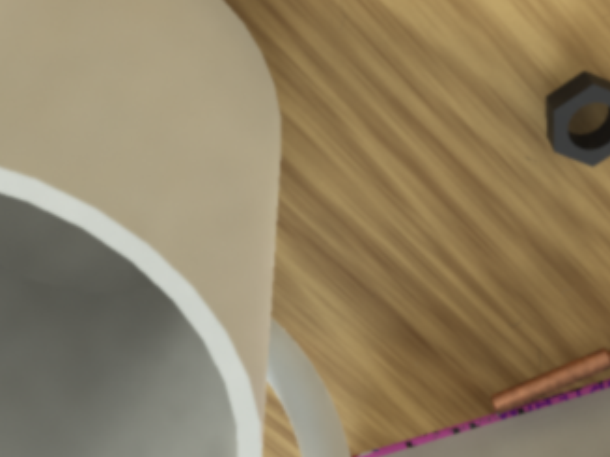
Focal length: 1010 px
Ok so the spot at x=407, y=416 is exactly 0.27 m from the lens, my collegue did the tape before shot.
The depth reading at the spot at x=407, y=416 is 0.27 m.
